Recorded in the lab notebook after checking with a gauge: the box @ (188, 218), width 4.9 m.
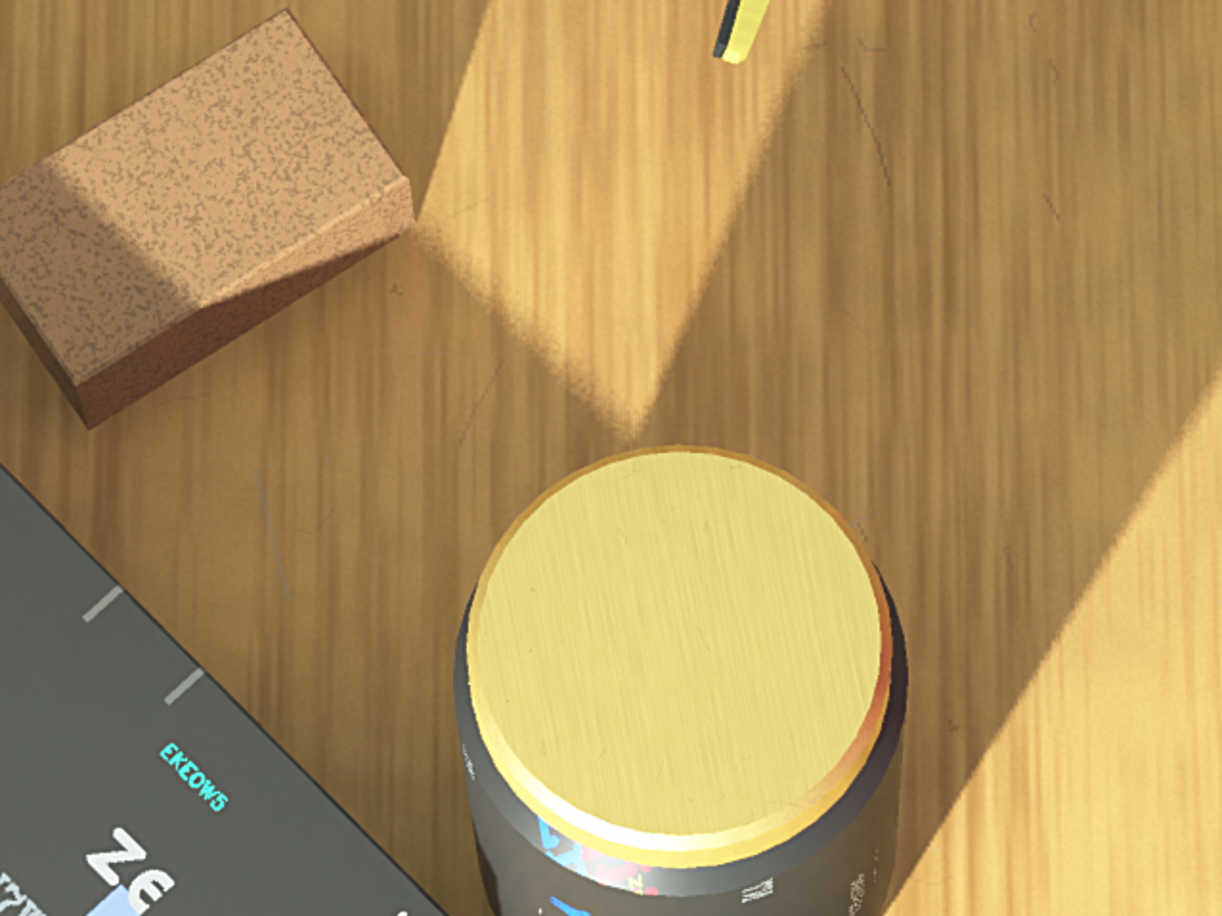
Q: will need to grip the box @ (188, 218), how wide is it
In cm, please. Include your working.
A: 4.9 m can't be right, so I'll go by the picture.
Depth ≈ 126.5 cm
Edge pixels: (121, 110), (256, 323)
Size in pixels = √((256 − 121)² + (323 − 110)²) = 252 px
Focal length ≈ 6500 px
Physical size = depth × size in pixels / focal length = 126.5 × 252 / 6500 = 4.9 cm
